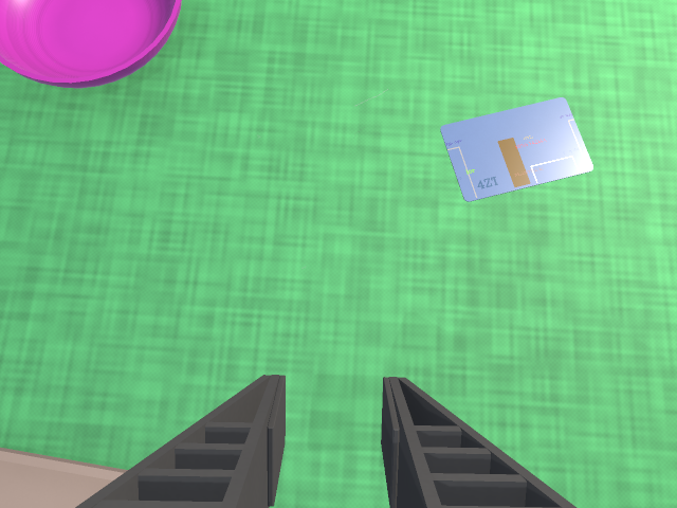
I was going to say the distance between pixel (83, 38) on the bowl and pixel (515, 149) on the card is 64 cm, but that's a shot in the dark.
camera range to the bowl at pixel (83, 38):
41 cm.
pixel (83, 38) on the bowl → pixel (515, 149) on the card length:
29 cm.
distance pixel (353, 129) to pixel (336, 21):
8 cm.
